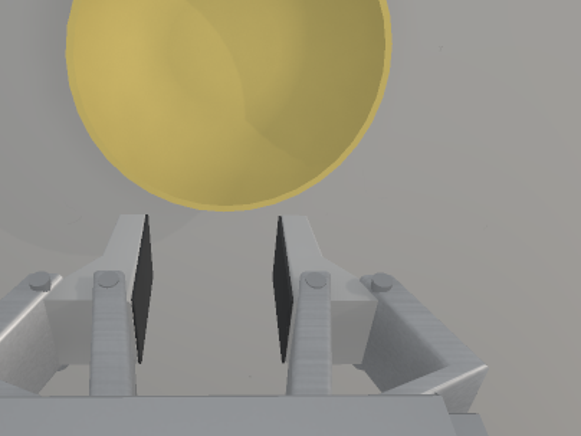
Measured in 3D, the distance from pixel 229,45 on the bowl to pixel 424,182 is 13.6 centimetres.
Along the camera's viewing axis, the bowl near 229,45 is 25 centimetres out.
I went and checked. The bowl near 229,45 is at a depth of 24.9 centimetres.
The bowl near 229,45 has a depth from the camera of 24.9 centimetres.
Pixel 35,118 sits 24.6 centimetres from the camera.
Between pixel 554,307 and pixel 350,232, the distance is 15.7 centimetres.
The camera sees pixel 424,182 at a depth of 31.3 centimetres.
